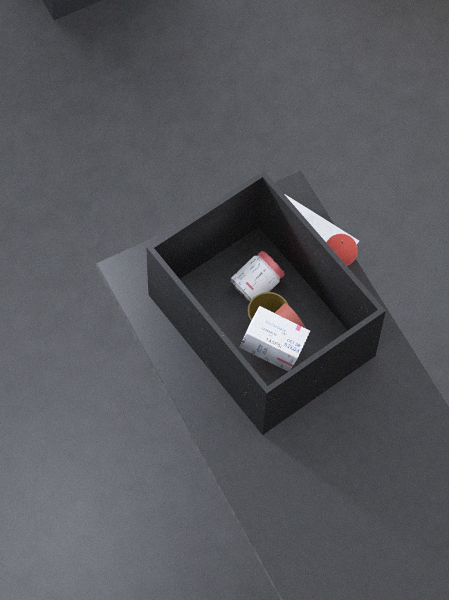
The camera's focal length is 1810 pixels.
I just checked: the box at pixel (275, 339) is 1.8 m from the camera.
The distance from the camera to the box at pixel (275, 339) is 1.8 m.
